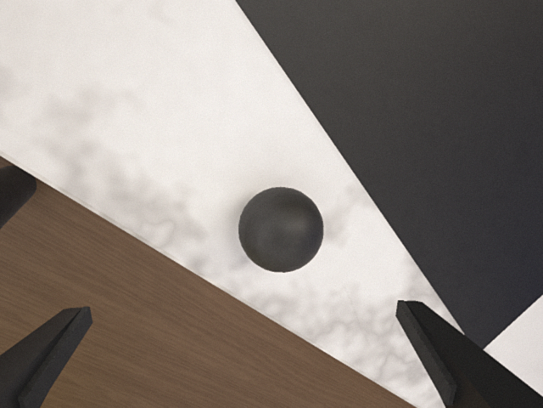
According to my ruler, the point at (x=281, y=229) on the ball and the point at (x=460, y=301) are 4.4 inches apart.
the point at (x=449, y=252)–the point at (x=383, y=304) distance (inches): 1.4
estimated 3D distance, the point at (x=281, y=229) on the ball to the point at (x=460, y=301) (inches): 4.4
